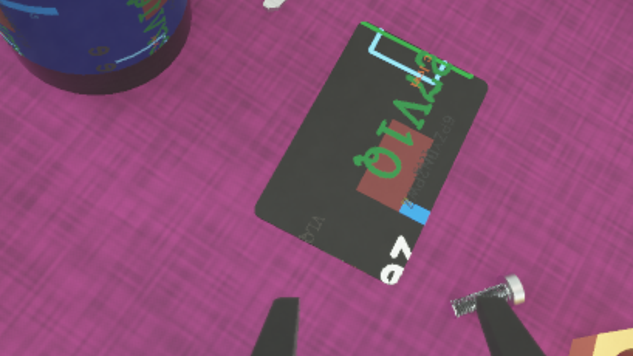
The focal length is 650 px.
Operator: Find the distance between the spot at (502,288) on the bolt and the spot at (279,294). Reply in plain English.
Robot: Straight-line distance, the spot at (502,288) on the bolt to the spot at (279,294): 0.073m.
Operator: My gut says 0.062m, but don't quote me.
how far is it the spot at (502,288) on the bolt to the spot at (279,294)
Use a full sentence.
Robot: In the real scene, the spot at (502,288) on the bolt and the spot at (279,294) are separated by 0.073m, point to point.
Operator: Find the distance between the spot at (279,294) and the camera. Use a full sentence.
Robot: The distance from the camera to the spot at (279,294) is 0.21m.
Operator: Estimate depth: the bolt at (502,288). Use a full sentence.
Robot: Relative to the camera, the bolt at (502,288) sits at a depth of 0.21m.
